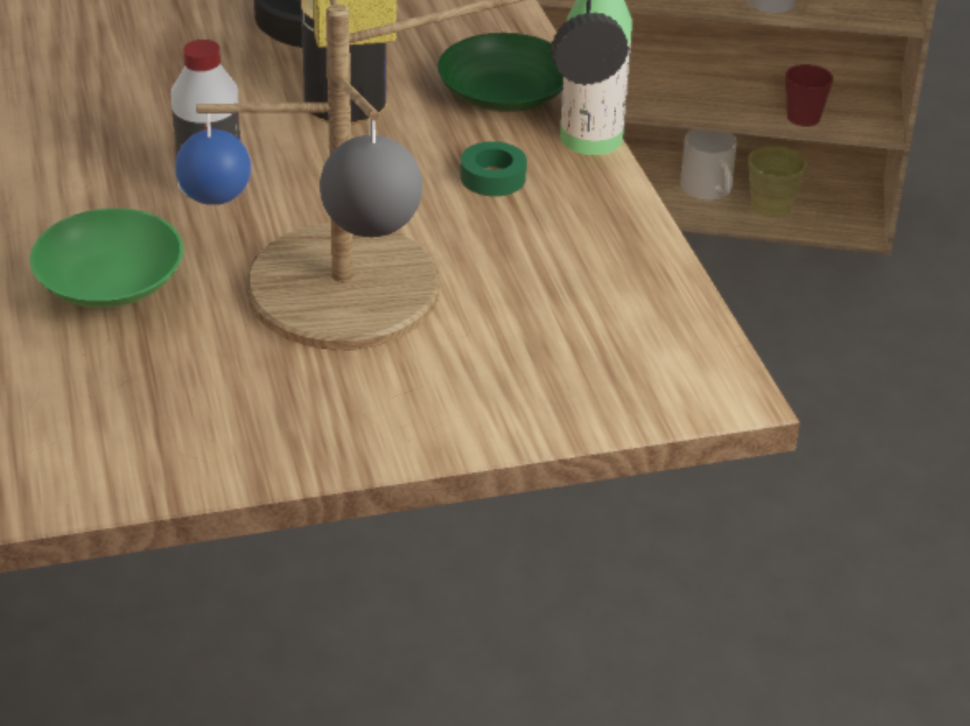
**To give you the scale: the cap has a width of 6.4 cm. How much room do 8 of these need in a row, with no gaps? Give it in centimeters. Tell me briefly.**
Going by the figure you gave, it's 51.2 cm.

